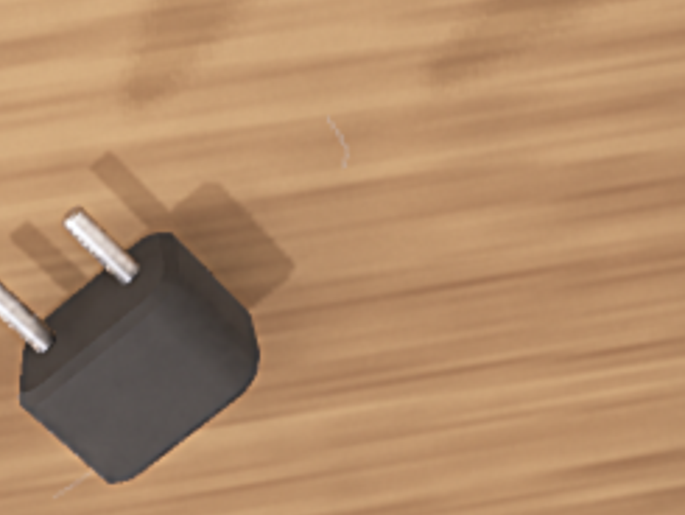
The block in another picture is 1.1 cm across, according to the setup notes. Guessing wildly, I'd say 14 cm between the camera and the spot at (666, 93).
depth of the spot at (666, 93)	21.5 cm
